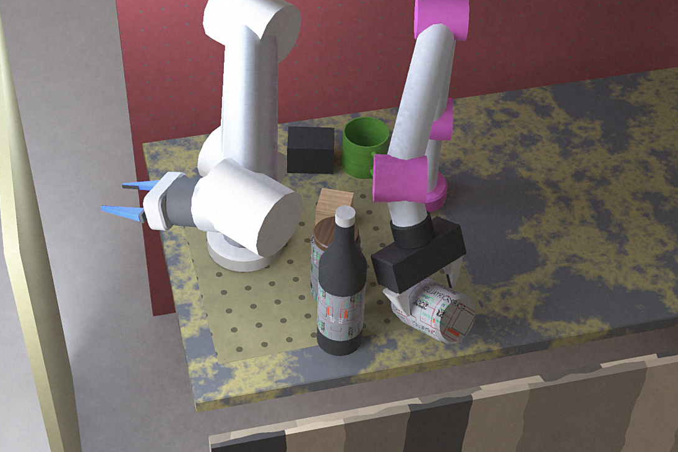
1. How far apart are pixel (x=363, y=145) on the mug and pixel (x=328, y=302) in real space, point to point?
~52cm
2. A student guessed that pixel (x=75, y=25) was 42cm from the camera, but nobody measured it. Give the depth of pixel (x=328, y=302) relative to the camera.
~201cm
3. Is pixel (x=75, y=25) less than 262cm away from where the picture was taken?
no
